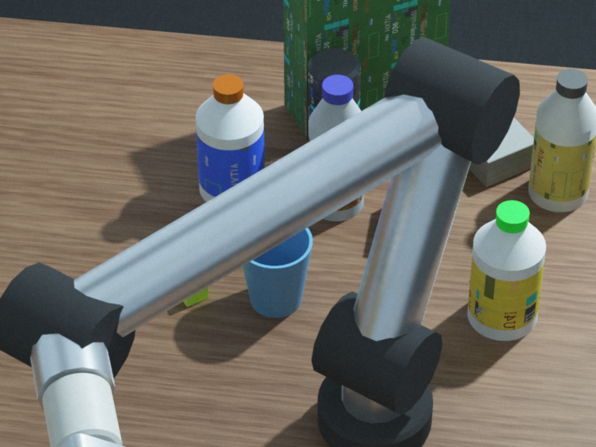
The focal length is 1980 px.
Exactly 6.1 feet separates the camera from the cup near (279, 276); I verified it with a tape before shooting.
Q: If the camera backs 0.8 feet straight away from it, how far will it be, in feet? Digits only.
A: 6.9
